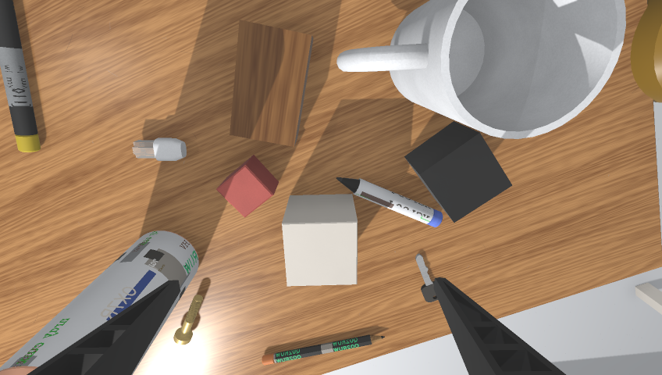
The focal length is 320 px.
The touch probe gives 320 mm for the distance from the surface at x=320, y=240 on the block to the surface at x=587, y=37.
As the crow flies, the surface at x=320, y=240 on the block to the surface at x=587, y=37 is 320 mm.
